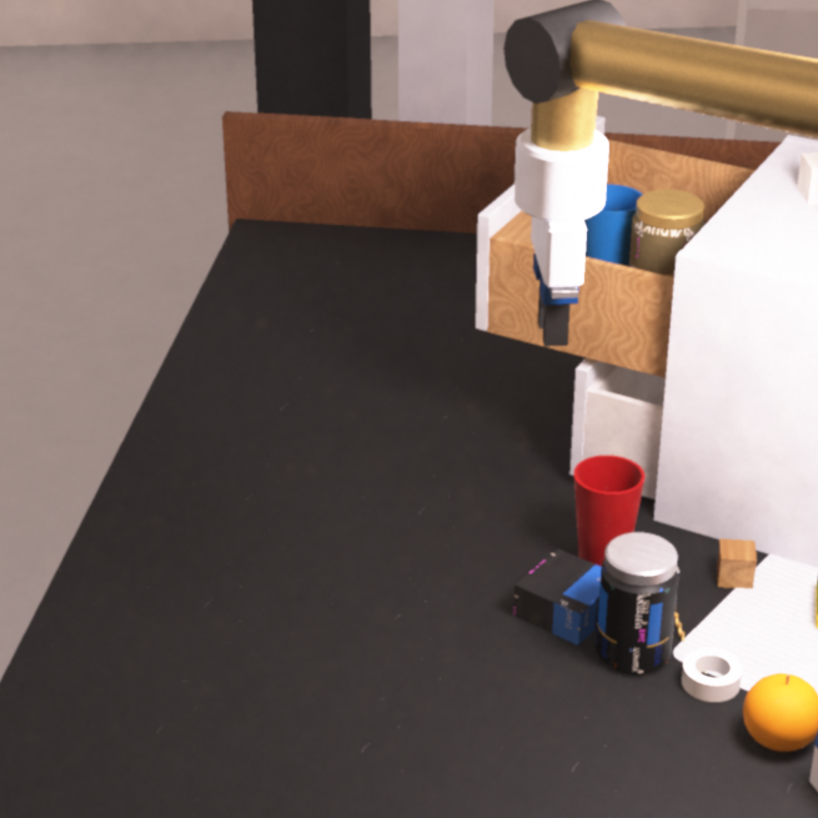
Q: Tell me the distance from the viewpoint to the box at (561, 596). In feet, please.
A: The depth is 5.5 ft.
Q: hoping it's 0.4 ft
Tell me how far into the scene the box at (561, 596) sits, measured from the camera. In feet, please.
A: 5.5 ft or so.
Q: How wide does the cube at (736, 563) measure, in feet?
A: Around 0.1 ft across.
